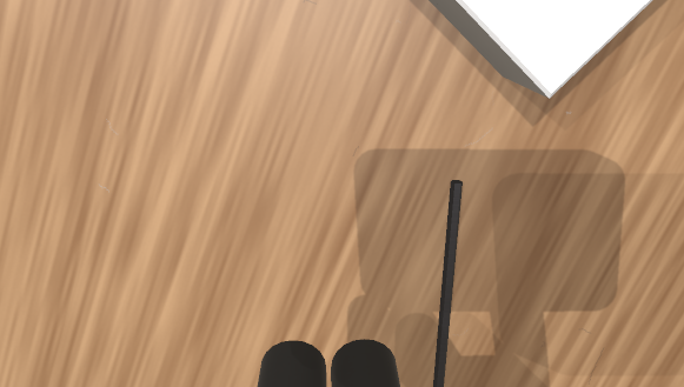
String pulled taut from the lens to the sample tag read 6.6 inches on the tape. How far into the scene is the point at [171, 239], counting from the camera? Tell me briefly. The z-distance from the camera to the point at [171, 239] is 6.3 inches.
